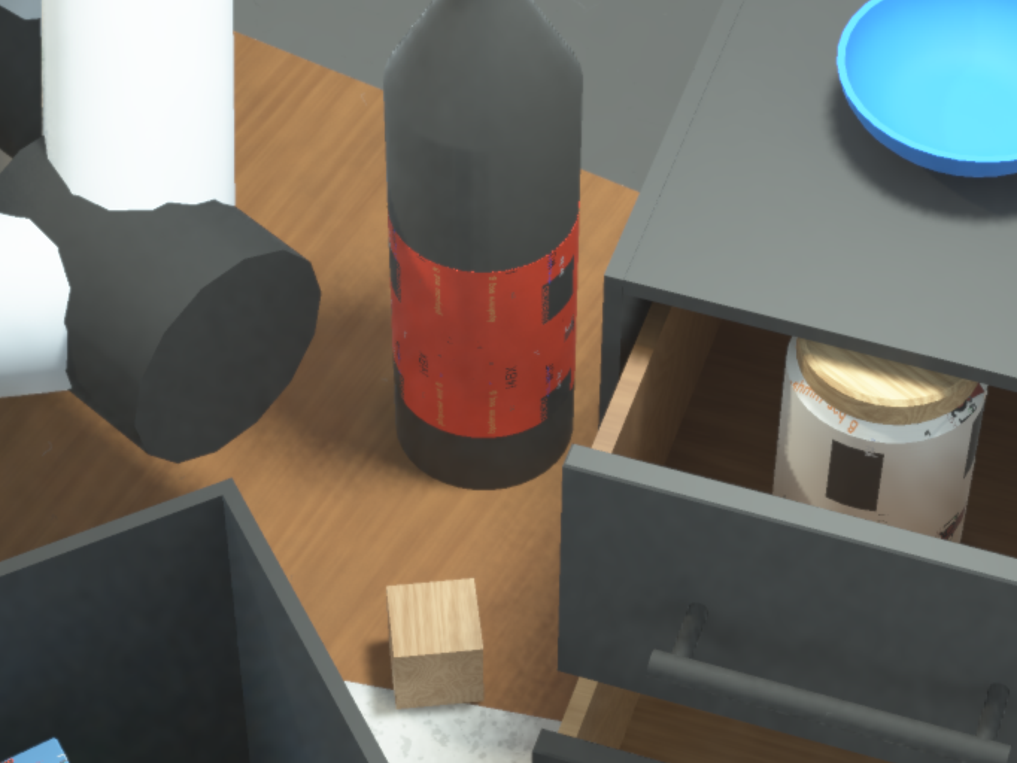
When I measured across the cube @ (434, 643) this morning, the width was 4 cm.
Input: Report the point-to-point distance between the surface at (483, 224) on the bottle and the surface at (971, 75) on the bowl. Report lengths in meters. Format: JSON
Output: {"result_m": 0.22}
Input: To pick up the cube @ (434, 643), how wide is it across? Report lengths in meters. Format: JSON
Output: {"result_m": 0.04}
